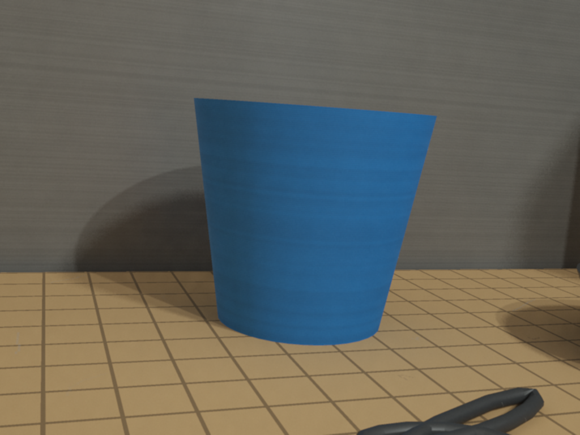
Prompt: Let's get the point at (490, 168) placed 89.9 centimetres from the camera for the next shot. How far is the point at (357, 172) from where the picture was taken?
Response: 21.5 centimetres

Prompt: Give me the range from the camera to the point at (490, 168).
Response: 38 centimetres

